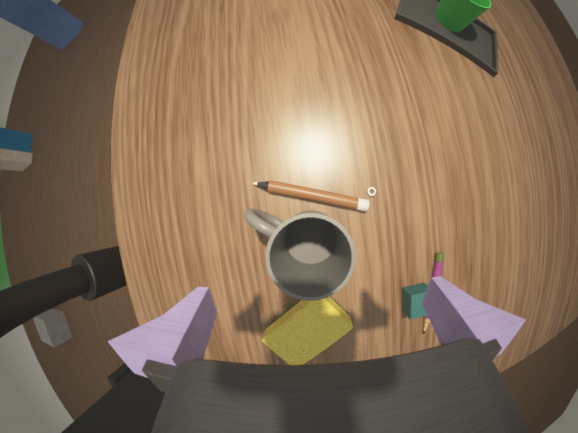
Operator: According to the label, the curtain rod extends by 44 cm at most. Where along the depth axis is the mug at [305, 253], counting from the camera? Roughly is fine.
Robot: approximately 28 cm
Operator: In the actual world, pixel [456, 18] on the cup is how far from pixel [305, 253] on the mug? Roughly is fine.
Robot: approximately 43 cm
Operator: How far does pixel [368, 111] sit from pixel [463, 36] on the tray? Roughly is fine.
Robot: approximately 27 cm
